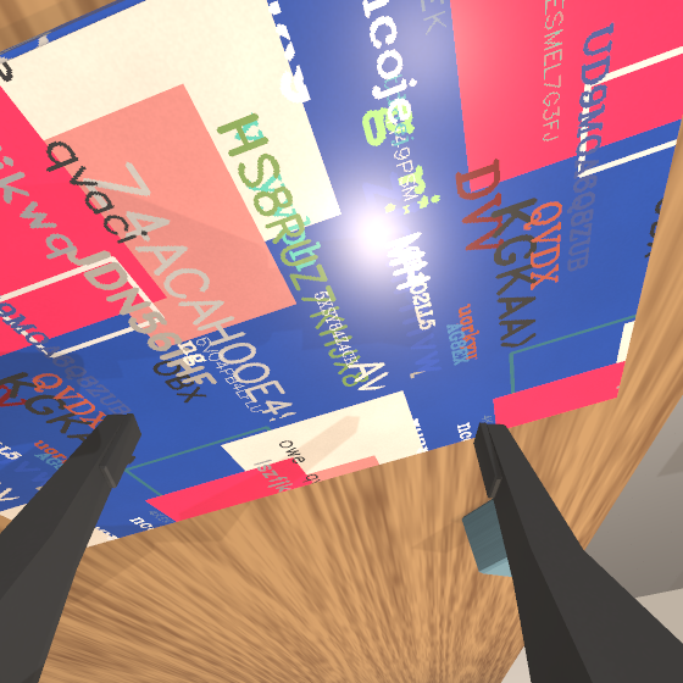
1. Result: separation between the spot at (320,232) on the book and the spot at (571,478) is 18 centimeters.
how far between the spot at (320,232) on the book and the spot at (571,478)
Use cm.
18
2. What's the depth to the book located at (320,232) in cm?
9
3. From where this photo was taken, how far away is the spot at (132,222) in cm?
8.3
